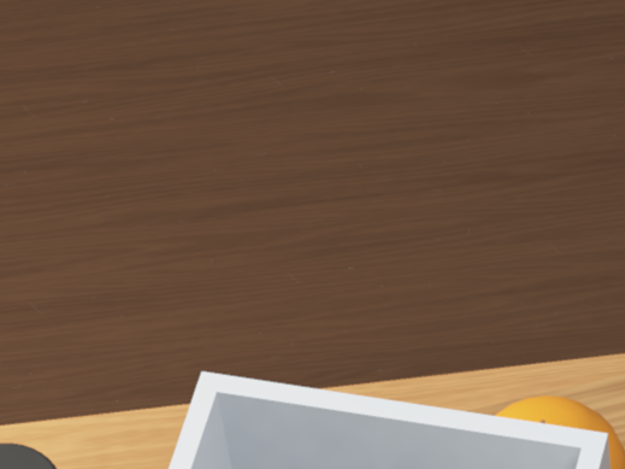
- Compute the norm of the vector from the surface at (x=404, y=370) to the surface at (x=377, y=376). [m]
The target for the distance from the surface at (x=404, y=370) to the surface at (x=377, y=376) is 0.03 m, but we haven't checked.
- 0.02 m.
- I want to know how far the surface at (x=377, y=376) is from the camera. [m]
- 3.21 m.
